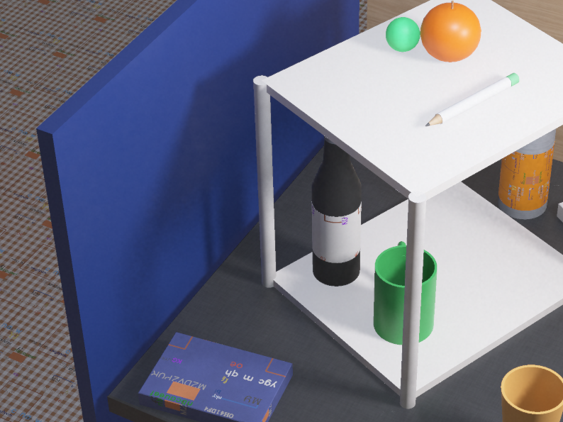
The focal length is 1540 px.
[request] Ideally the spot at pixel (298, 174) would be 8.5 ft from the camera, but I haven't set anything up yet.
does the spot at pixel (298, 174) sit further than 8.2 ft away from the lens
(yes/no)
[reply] no
